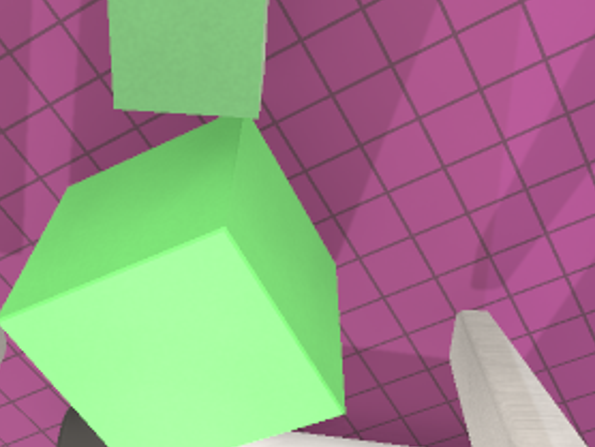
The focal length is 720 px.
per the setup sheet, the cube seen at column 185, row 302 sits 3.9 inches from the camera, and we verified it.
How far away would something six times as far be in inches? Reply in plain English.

That would be 23.4 inches.

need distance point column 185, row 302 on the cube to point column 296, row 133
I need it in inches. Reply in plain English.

1.6 inches

